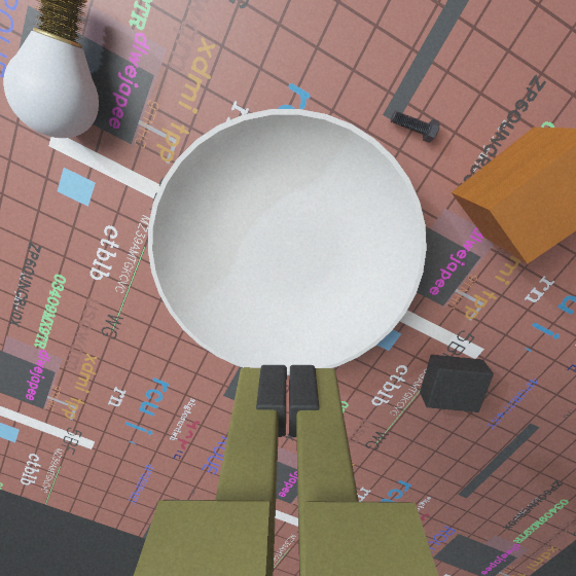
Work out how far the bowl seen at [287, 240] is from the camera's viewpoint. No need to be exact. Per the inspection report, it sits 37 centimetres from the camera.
37 centimetres
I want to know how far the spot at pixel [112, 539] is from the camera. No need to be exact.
around 239 centimetres
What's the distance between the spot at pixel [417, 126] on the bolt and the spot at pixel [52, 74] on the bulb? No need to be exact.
around 28 centimetres
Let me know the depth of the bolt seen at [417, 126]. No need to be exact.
around 32 centimetres
